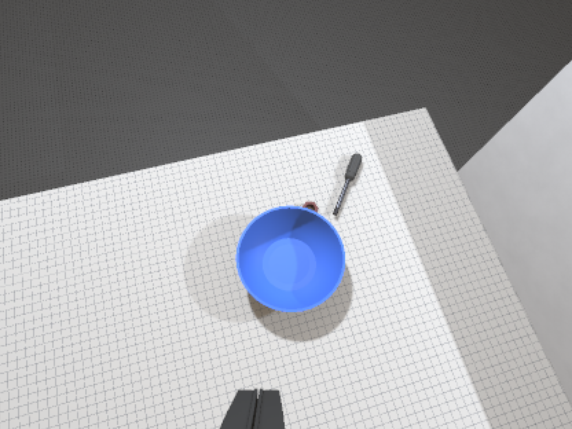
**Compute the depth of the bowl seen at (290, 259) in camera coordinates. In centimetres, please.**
Roughly 45 cm.

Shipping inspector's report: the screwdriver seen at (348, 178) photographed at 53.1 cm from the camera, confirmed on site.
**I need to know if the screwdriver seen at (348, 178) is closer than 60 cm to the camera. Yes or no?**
Yes.

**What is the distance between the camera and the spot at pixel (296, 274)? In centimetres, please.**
Roughly 48.3 cm.

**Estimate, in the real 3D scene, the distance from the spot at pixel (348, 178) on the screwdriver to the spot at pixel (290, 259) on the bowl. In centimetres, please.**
Roughly 14.8 cm.

